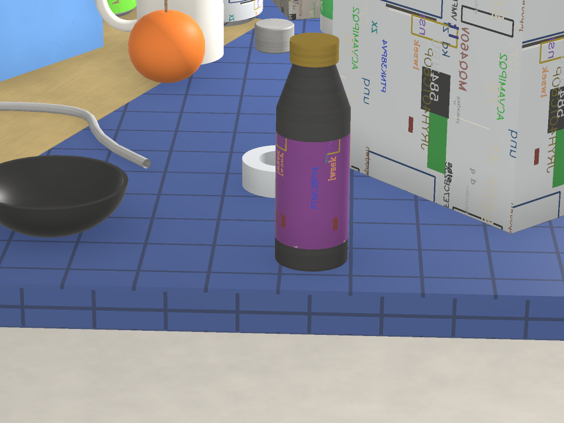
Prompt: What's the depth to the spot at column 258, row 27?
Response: 161.9 cm.

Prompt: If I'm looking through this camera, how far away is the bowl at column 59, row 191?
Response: 128.8 cm.

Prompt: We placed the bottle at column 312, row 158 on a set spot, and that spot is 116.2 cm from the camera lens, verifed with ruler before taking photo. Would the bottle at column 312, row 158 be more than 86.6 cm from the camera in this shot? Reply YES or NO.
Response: YES.

